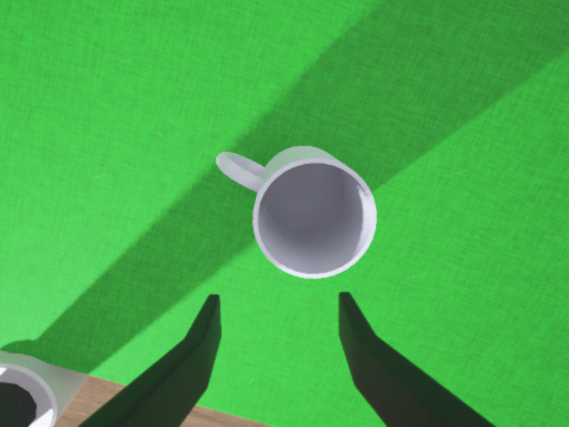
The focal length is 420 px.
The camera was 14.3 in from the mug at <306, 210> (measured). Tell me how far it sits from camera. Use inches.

14.3

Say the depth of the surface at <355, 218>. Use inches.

12

